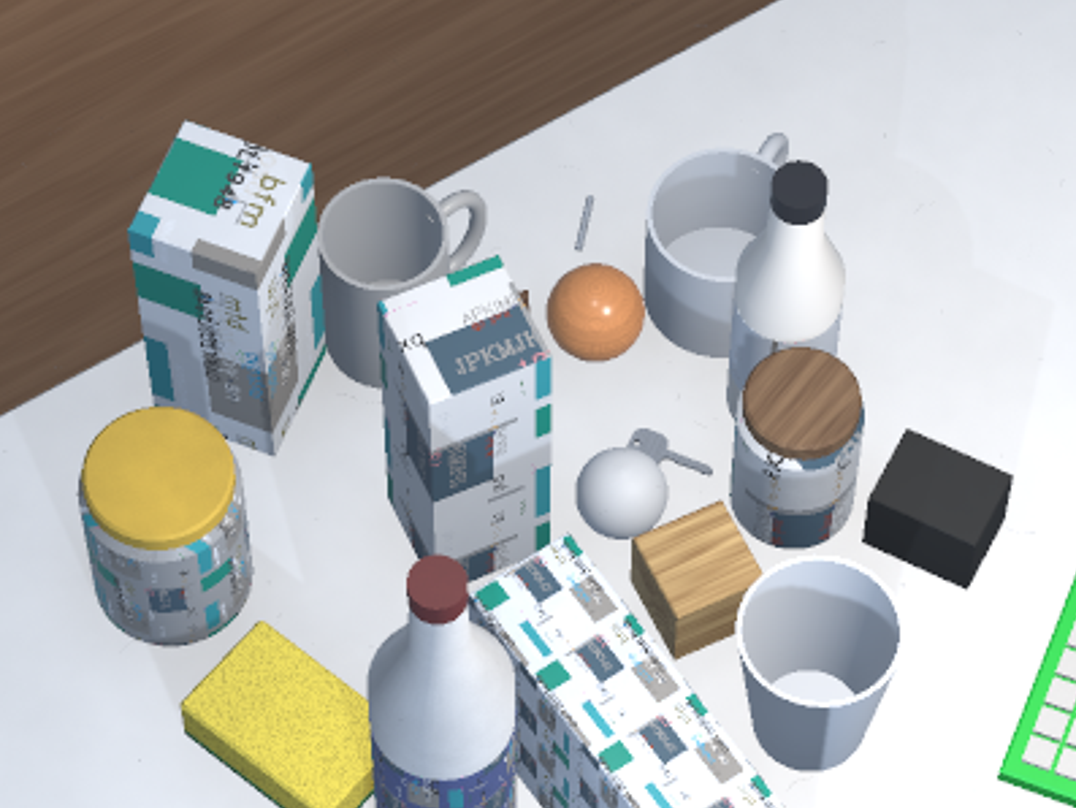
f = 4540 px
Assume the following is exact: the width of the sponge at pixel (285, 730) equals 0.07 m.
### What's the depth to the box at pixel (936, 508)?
2.38 m

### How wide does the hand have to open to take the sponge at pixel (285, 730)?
0.07 m

